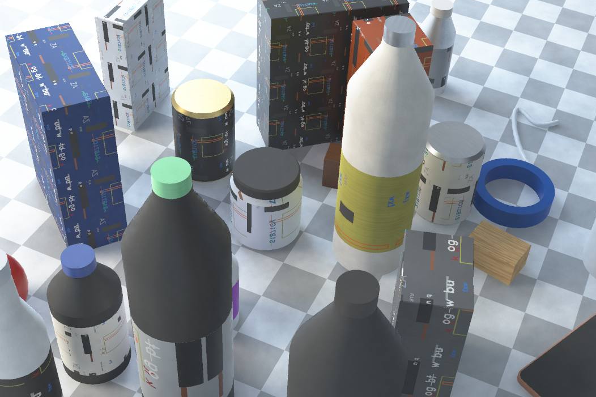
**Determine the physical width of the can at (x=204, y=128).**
Around 2.8 inches

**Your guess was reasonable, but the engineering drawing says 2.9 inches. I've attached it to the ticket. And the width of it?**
2.9 inches

